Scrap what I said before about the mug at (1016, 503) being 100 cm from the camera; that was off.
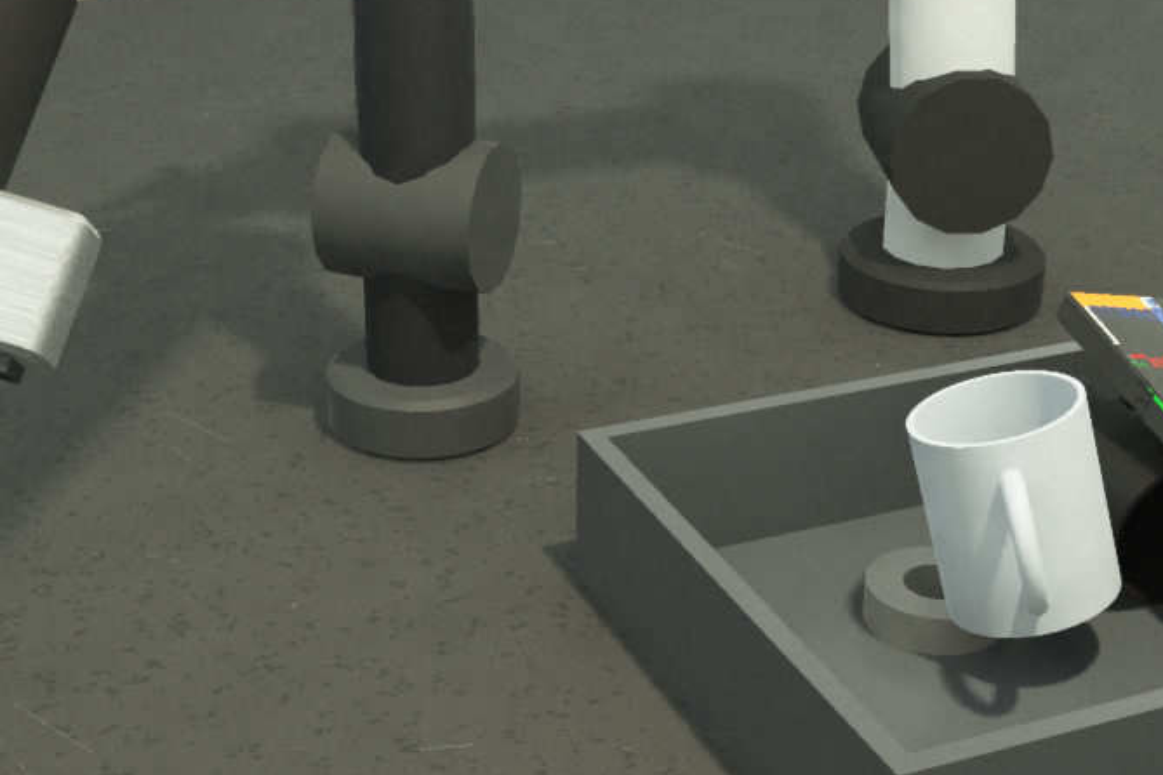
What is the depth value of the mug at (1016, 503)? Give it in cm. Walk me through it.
Actual size: about 7.6 cm
Edges: (928, 521), (1102, 488)
Size in the image = sqrt((1102 - 928)^2 + (521 - 488)^2) = 177 px
Focal length: about 2230 px
Distance from the camera = focal length * actual size / size in the image = 2230 * 7.6 / 177 = 95.8 cm
